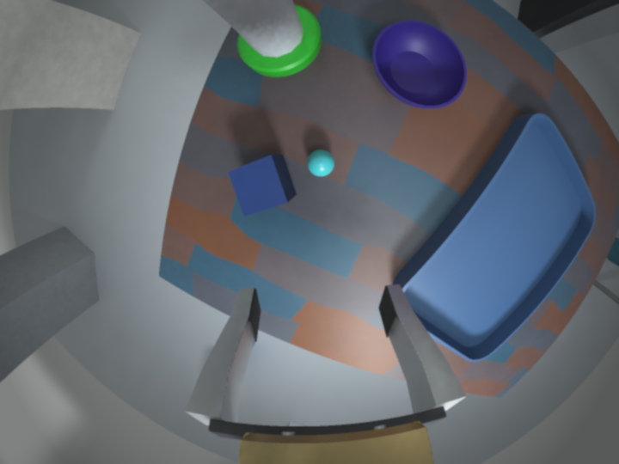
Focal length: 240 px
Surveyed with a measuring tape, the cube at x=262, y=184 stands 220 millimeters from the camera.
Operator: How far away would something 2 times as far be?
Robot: 440 millimeters
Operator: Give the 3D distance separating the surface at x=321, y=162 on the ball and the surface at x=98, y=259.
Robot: 2254 millimeters
